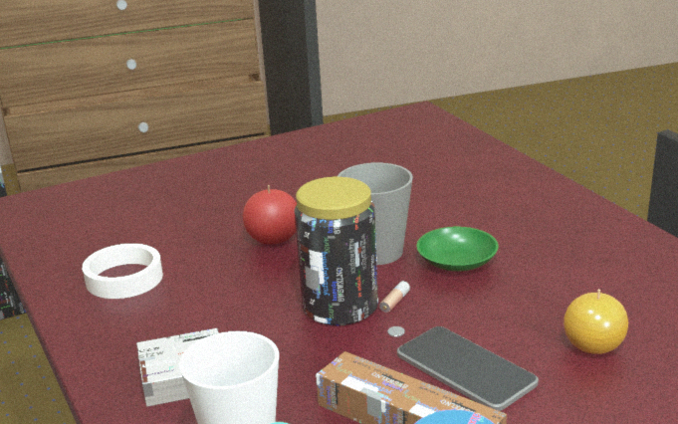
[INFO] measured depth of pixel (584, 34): 372 centimetres
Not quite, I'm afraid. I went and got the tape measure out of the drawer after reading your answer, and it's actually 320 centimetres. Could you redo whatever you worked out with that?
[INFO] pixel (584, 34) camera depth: 320 centimetres
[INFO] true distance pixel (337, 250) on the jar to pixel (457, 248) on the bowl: 20.6 centimetres
